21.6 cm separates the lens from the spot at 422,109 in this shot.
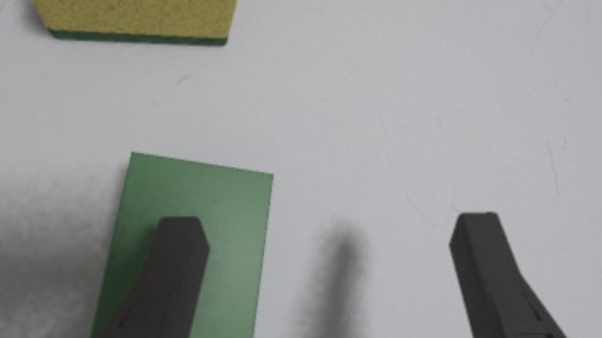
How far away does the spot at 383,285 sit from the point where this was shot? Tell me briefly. 19 cm from the camera.
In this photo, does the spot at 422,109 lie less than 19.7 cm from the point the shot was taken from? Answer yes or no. No
